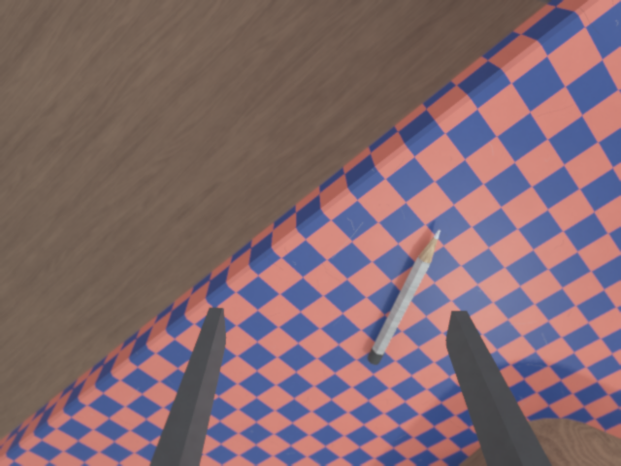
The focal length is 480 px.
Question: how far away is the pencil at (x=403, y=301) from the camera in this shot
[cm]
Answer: 26.1cm

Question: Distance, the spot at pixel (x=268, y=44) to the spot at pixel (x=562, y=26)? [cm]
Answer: 89.3cm

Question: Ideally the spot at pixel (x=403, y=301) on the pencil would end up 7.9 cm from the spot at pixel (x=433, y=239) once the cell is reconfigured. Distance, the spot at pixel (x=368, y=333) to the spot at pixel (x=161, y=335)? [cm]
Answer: 12.1cm

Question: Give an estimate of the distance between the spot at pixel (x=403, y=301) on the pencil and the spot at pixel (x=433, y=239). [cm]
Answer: 4cm

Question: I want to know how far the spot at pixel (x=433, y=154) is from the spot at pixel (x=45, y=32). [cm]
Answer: 104.7cm

